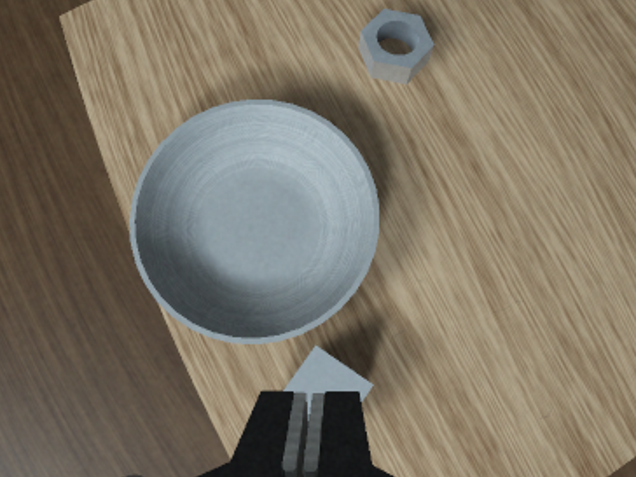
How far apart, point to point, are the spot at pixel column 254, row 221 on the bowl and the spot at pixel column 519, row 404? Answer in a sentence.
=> Going straight from the spot at pixel column 254, row 221 on the bowl to the spot at pixel column 519, row 404 covers 17.8 cm.
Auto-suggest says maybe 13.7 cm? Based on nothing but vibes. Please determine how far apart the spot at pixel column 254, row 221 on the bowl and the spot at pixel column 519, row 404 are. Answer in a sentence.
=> The spot at pixel column 254, row 221 on the bowl and the spot at pixel column 519, row 404 are 17.8 cm apart.
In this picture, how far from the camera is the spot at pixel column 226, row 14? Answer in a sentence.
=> The camera depth at the spot at pixel column 226, row 14 is 35.9 cm.
